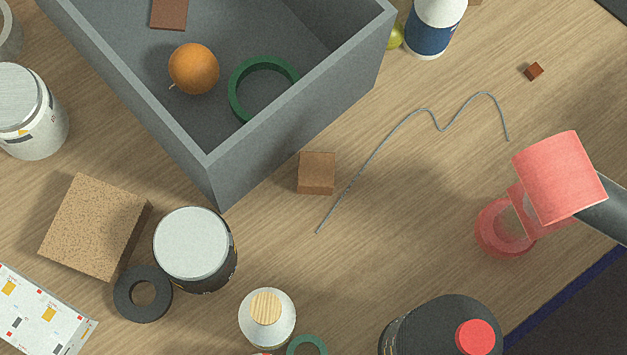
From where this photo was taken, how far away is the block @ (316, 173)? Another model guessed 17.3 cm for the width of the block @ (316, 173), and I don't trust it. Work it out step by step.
Actual size ~ 4.3 cm
Edges: (298, 172), (333, 174)
Size in the image = sqrt((333 - 298)**2 + (174 - 172)**2) = 35 px
Focal length ~ 770 px
Distance from the camera = focal length * actual size / size in the image = 770 * 4.3 / 35 = 94.6 cm
